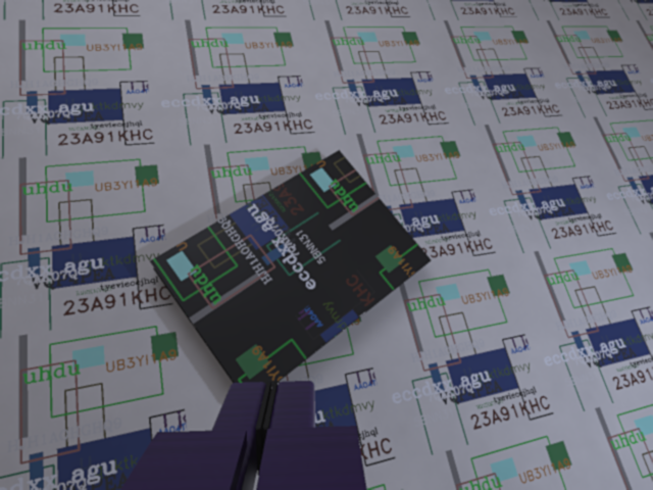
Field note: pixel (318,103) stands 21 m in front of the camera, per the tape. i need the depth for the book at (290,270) 17.2 inches
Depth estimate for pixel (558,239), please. 21.4 inches
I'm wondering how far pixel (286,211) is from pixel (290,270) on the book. 2.4 inches
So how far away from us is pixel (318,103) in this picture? I think there's been a mix-up: it looks like 21.4 inches, not 21 m.
